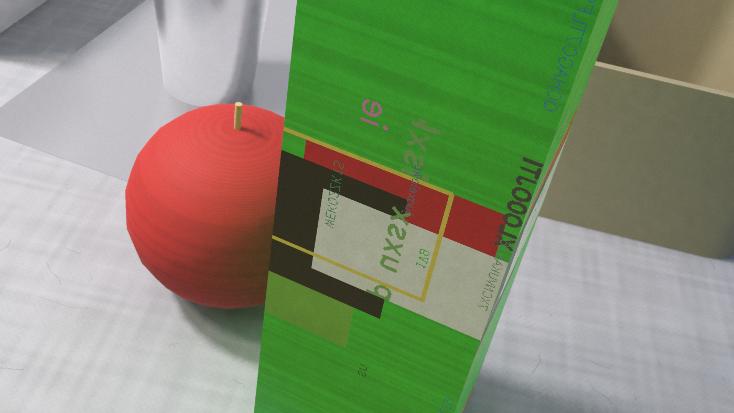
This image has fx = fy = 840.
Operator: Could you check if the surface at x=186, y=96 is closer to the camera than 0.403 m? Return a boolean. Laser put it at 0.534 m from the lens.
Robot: false
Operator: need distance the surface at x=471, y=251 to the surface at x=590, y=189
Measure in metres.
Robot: 0.26 m
